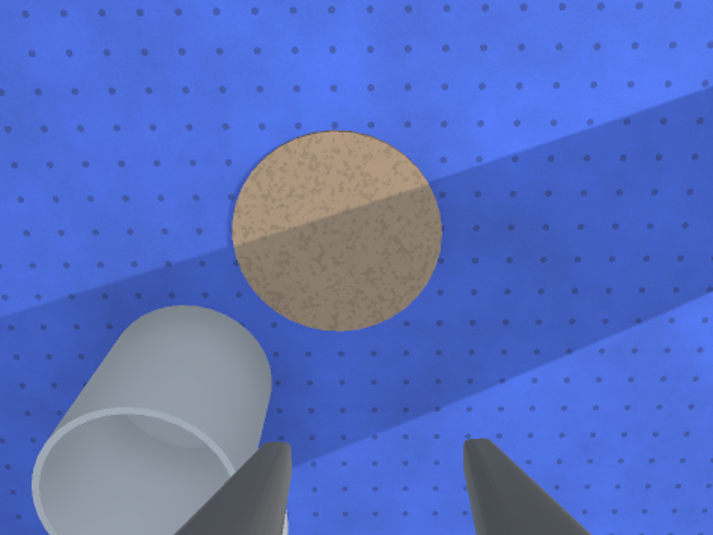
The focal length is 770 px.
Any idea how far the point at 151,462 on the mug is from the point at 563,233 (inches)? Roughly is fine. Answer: 9 in
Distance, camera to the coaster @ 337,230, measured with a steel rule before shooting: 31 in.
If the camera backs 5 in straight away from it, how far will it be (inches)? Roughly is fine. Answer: 36 in
